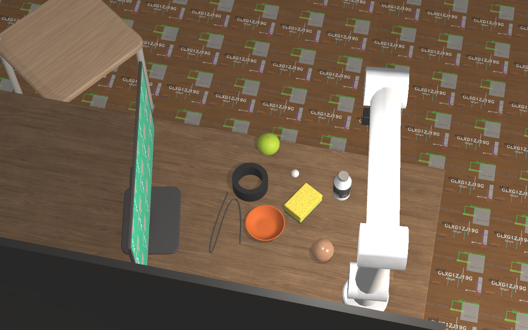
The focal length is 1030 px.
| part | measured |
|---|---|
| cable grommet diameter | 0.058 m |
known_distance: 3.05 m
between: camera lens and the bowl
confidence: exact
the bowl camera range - 3.05 m.
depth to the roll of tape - 3.11 m.
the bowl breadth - 0.12 m.
